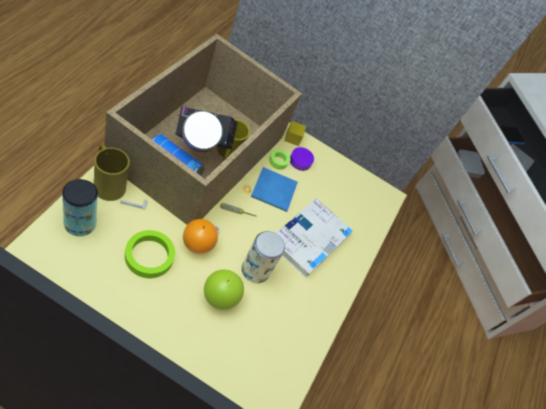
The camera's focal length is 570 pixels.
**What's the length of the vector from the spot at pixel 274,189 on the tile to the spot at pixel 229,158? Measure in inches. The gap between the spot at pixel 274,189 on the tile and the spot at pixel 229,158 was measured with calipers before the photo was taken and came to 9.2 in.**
9.2

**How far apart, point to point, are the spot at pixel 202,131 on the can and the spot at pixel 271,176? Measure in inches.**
10.5

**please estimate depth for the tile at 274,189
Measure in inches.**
56.9

